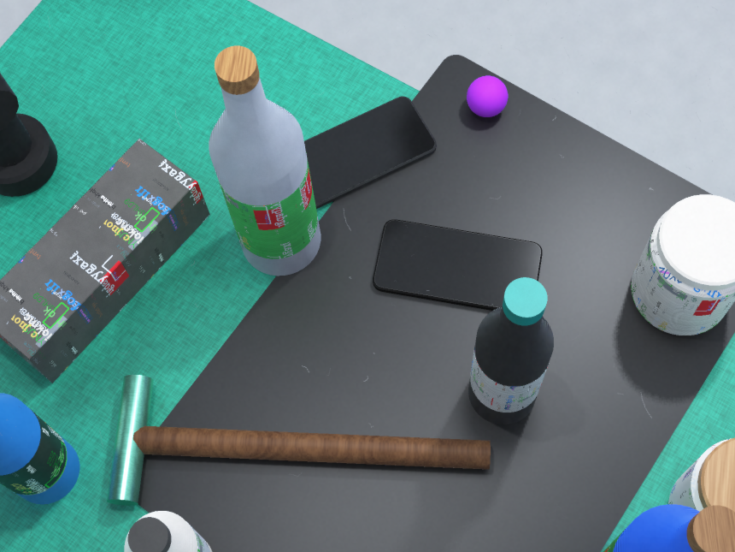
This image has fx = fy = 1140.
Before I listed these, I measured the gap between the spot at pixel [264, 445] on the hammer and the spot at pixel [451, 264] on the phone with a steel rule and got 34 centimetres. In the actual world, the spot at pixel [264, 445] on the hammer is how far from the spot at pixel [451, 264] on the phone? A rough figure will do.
34 centimetres
